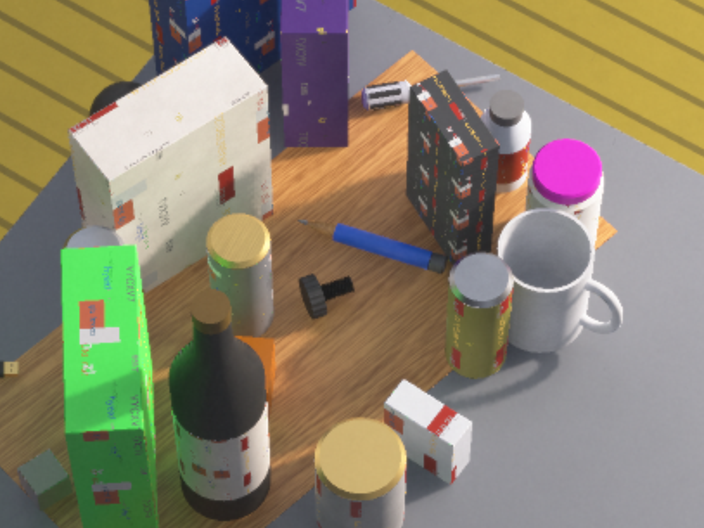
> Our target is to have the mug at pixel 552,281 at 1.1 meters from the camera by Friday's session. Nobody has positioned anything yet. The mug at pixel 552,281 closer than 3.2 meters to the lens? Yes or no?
Yes
